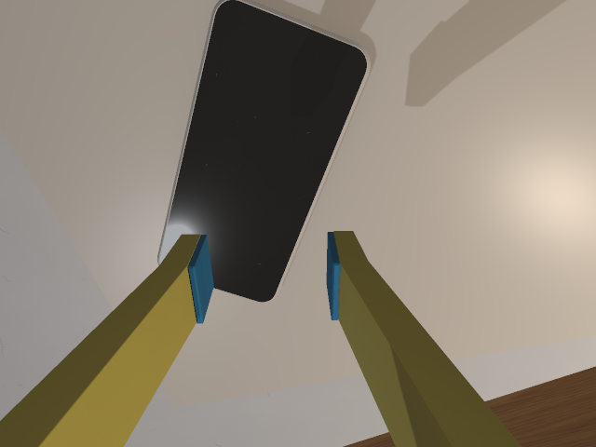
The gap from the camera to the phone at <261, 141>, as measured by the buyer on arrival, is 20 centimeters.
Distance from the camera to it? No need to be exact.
20 centimeters
